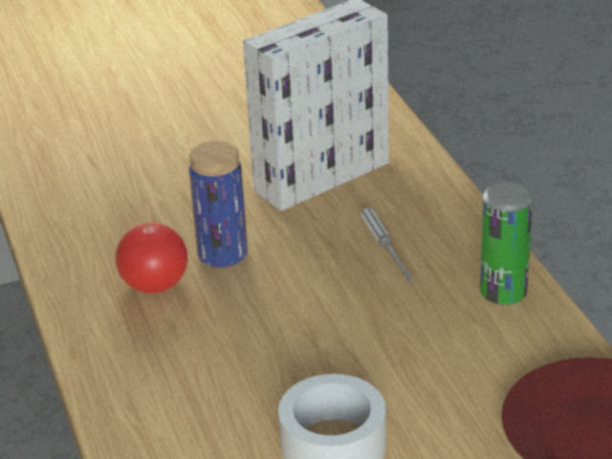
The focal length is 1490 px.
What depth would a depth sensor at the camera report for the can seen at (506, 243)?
1.6 meters
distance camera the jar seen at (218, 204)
1.67 meters
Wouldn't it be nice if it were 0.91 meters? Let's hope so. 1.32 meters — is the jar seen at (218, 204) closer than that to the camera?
no
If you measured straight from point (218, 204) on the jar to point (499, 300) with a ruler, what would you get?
0.33 meters
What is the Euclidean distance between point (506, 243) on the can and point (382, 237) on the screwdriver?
0.19 meters
